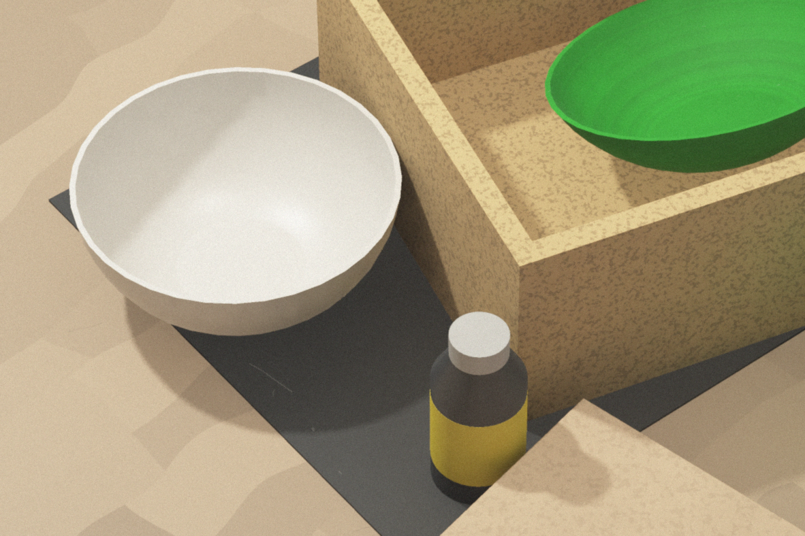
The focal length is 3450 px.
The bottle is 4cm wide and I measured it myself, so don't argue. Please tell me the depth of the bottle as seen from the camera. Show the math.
Real size ~ 4.0 cm (your figure)
Edges: (430, 408), (526, 408)
Size in the image = 526 - 430 = 96 px
Depth = focal length * real size / size in the image = 3450 * 4.0 / 96 = 143.8 cm
